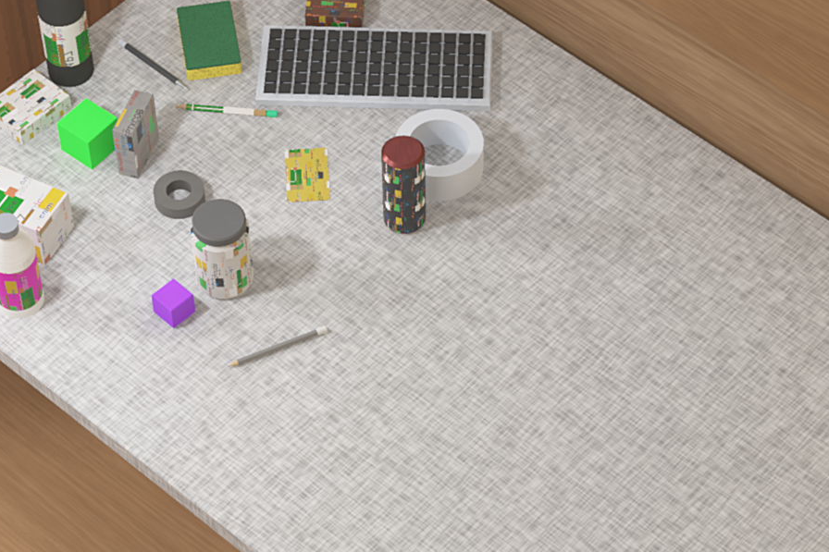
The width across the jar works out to 0.07 metres.
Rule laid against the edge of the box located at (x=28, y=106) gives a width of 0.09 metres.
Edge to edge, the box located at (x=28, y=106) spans 0.09 metres.
